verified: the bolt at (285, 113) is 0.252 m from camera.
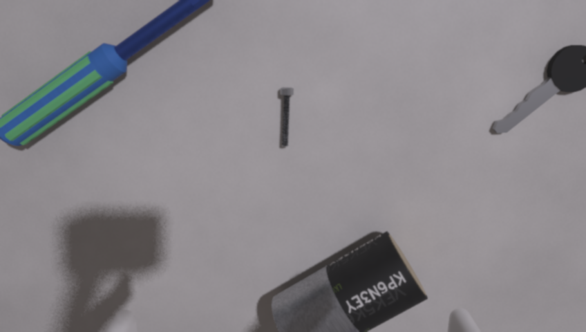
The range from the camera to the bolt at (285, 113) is 0.252 m.
